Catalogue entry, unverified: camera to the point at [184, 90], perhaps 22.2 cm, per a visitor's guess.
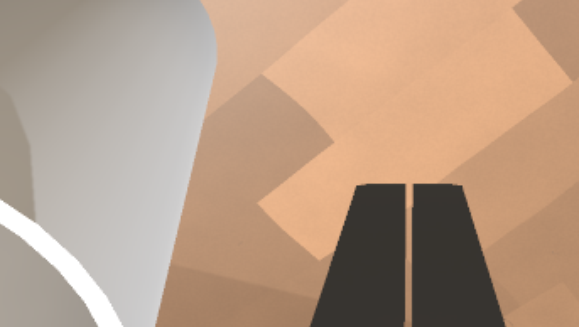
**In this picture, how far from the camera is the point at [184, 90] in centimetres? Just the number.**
16.1

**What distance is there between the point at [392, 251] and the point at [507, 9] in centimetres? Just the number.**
10.7

